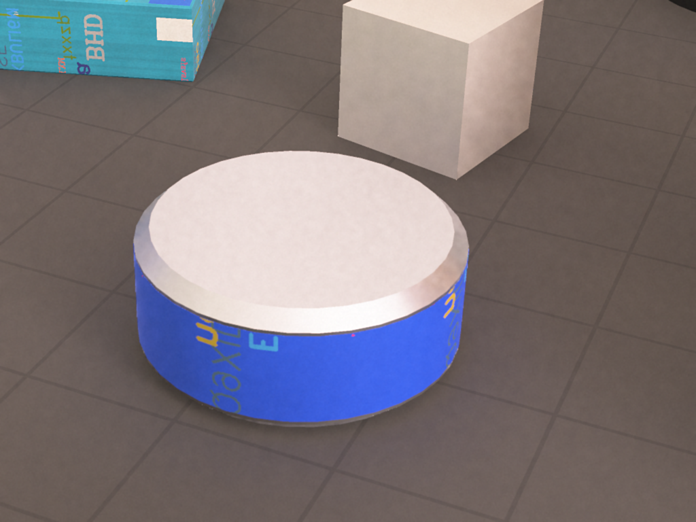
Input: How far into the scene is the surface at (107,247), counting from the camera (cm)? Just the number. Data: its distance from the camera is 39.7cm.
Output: 39.7
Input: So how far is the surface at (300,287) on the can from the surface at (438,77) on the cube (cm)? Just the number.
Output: 13
